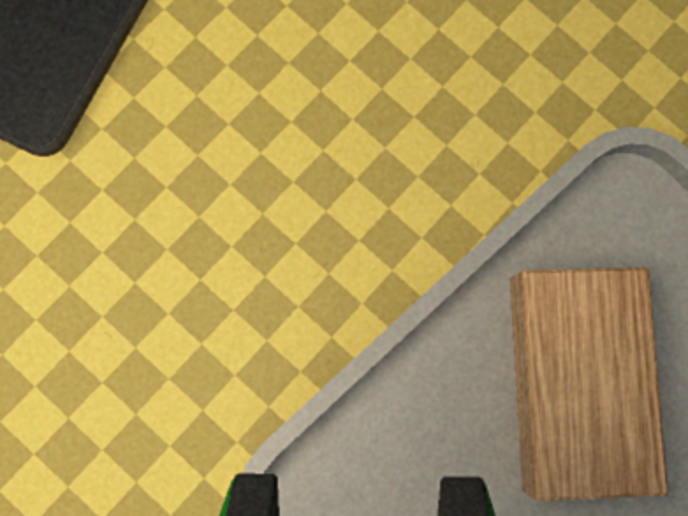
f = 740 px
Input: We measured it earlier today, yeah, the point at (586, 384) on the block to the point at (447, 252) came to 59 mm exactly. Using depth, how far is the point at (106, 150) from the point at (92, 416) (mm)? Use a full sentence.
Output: Taking depth into account, the point at (106, 150) and the point at (92, 416) are 83 mm apart.
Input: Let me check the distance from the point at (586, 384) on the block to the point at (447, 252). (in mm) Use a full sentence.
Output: A string stretched from the point at (586, 384) on the block to the point at (447, 252) would measure 59 mm.
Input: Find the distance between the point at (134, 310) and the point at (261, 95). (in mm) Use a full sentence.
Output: Measured in 3D, the distance from the point at (134, 310) to the point at (261, 95) is 79 mm.
